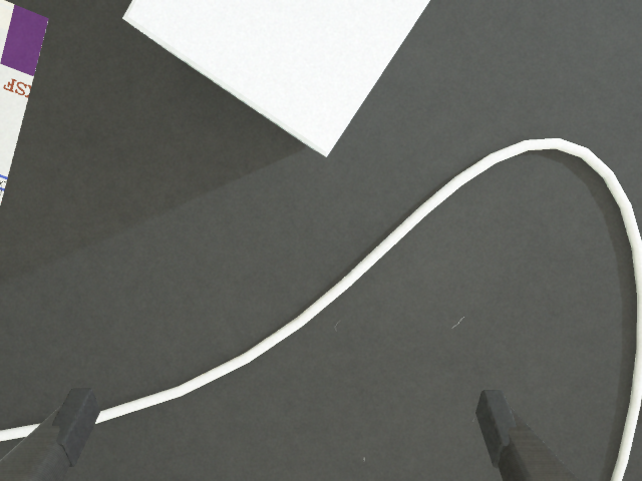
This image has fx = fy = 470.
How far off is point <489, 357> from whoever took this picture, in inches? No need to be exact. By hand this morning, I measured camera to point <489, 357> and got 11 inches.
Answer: 11 inches
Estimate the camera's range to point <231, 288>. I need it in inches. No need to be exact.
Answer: Around 10 inches
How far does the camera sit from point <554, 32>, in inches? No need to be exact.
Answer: Around 9 inches
